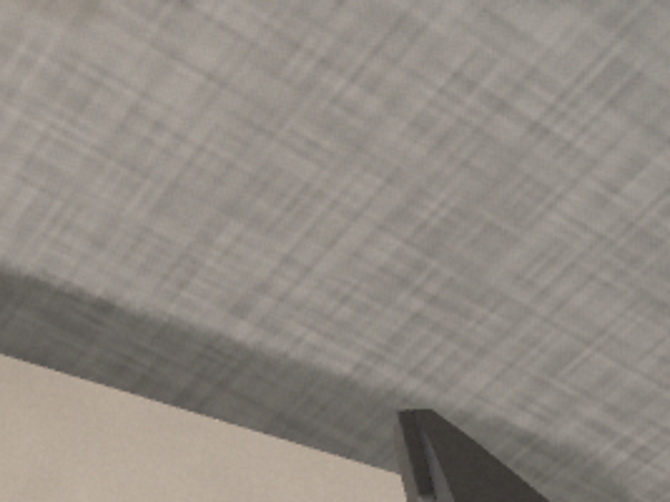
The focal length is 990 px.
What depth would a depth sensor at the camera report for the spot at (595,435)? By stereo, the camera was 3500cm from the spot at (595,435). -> 3500cm can't be right. It looks like about 28.8cm.
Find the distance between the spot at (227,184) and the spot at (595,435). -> 12.9cm
